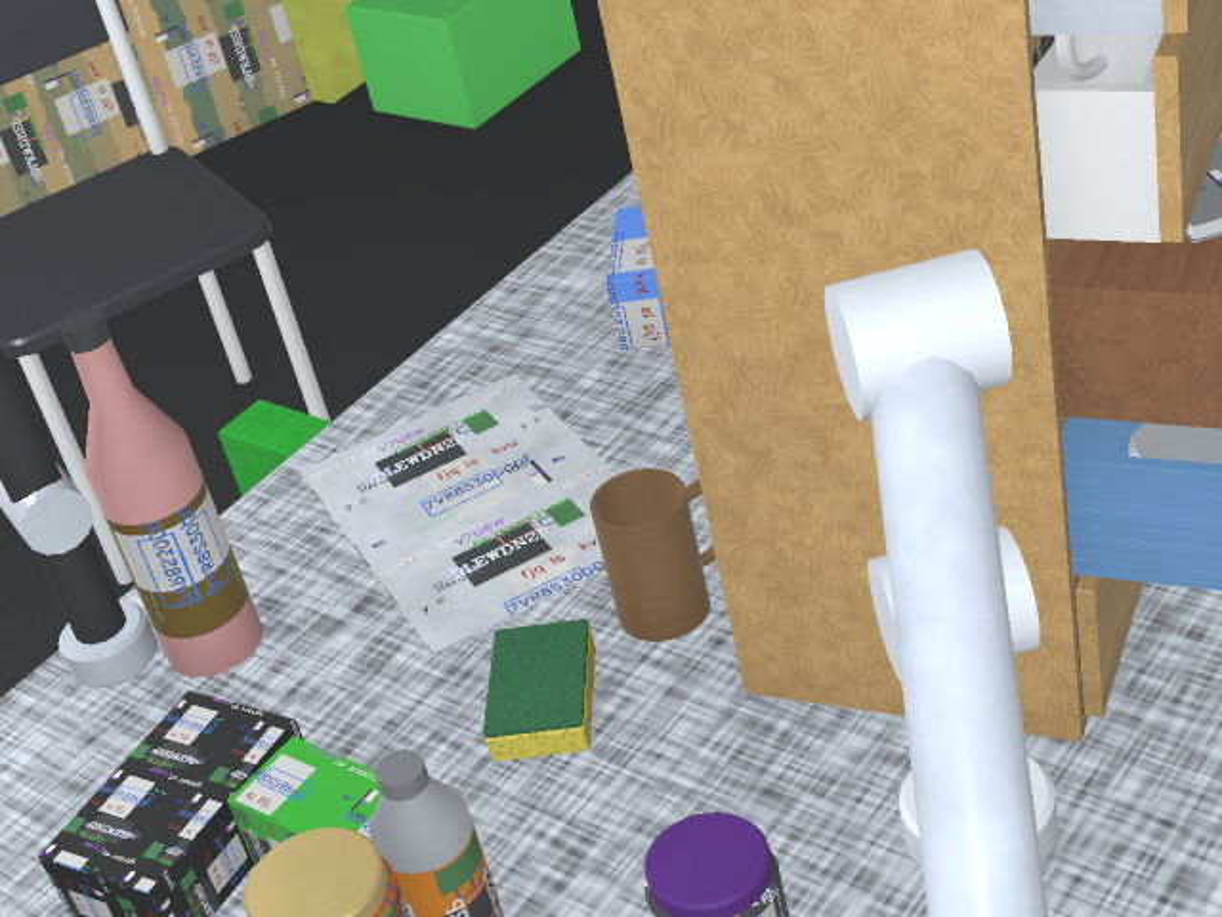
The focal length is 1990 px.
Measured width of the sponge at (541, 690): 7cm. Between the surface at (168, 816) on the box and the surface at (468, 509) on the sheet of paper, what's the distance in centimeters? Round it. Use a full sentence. Between the surface at (168, 816) on the box and the surface at (468, 509) on the sheet of paper, the distance is 38cm.
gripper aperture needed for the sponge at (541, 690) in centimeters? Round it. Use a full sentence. The sponge at (541, 690) measures 7cm across.
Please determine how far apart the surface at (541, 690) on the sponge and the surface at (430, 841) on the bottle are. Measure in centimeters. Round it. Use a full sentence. Between the surface at (541, 690) on the sponge and the surface at (430, 841) on the bottle, the distance is 21cm.
